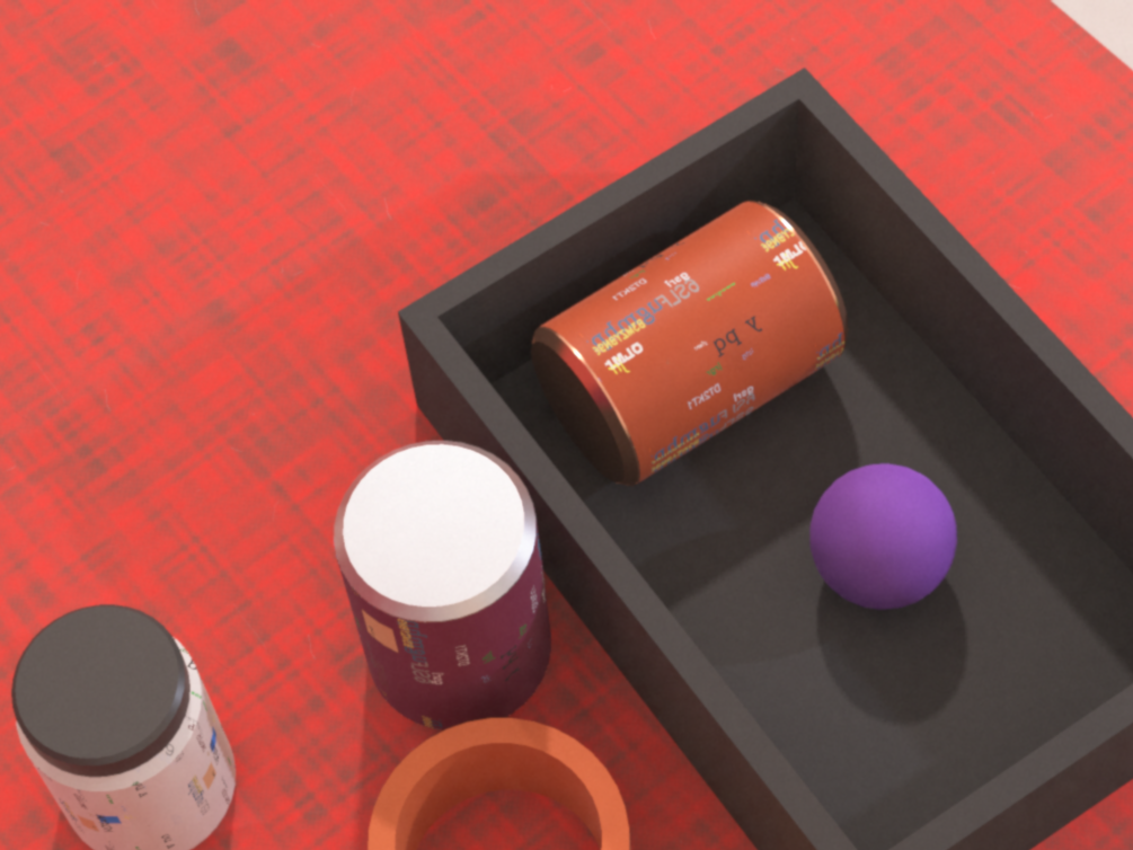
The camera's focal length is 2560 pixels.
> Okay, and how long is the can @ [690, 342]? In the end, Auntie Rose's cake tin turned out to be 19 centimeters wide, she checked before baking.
12.5 centimeters
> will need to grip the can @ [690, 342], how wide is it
7.3 centimeters
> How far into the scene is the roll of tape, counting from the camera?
97.6 centimeters
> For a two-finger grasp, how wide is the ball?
5.5 centimeters
